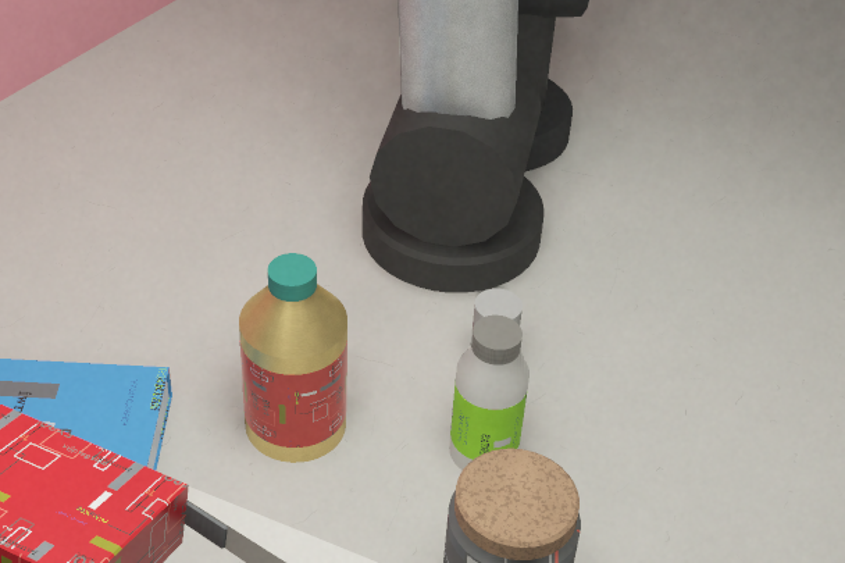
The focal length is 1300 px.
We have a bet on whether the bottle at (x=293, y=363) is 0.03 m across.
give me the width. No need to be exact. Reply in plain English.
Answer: I'd say 0.07 m.
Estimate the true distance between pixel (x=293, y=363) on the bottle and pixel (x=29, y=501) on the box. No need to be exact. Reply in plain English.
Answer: Looks like 0.35 m.
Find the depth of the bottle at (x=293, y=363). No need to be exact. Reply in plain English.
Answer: Roughly 0.8 m from the viewpoint.
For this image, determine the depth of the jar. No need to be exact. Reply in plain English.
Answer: The jar sits about 0.69 m away.
